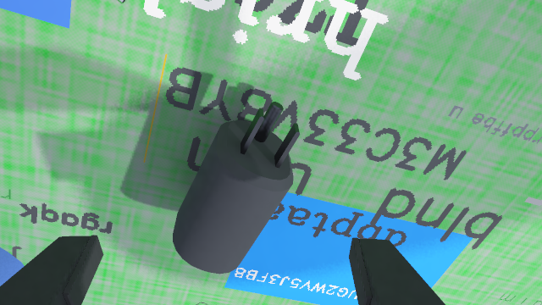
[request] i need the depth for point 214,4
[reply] Approx. 5.1 inches
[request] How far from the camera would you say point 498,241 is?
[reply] Approx. 7.8 inches
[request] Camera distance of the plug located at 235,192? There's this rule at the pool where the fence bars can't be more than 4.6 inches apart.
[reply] Approx. 5 inches
